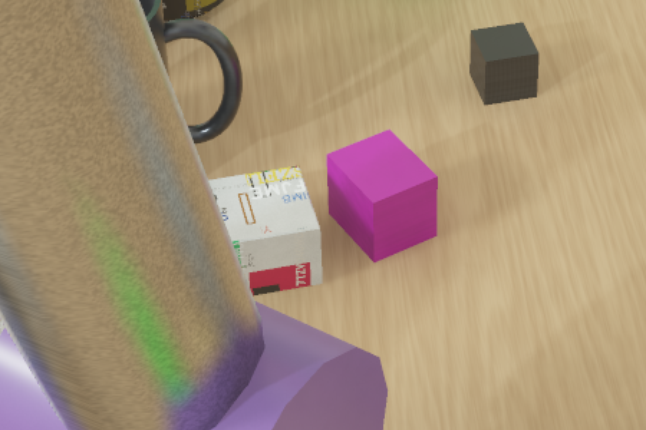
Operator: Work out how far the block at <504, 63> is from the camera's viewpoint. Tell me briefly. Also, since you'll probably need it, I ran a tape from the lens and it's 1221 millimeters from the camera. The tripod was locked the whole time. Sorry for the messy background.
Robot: Depth: 1221 millimeters.
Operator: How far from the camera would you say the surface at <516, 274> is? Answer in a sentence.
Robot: It's 1120 millimeters away.
